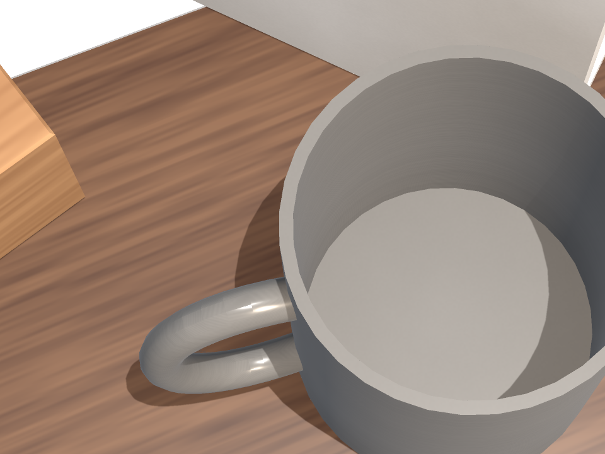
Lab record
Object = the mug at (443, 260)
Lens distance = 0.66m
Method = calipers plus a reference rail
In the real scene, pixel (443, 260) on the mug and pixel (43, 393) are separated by 0.15m, point to point.
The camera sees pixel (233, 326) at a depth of 0.54m.
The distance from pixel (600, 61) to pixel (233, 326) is 0.21m.
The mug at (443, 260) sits 0.66m from the camera.
